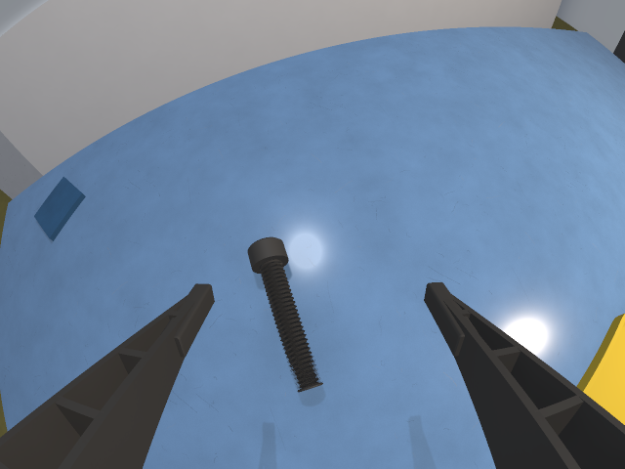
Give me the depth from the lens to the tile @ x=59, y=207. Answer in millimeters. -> 297
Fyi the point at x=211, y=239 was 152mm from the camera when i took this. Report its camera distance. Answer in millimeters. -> 152
